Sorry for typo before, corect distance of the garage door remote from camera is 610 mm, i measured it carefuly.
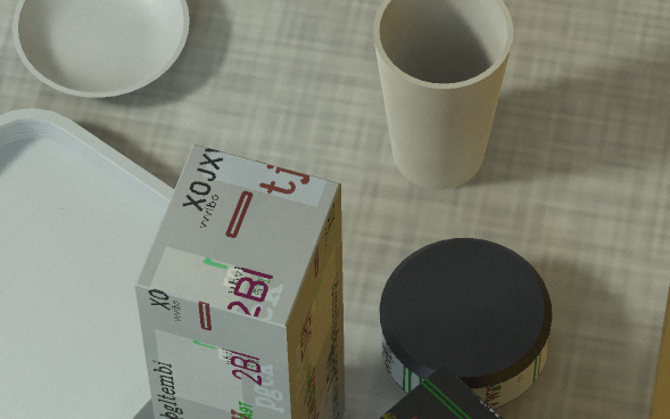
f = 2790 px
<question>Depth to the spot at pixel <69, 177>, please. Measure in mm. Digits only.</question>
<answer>1454</answer>
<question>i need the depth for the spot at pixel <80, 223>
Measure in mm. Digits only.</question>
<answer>1439</answer>
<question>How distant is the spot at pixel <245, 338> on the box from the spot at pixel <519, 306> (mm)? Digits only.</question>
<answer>228</answer>
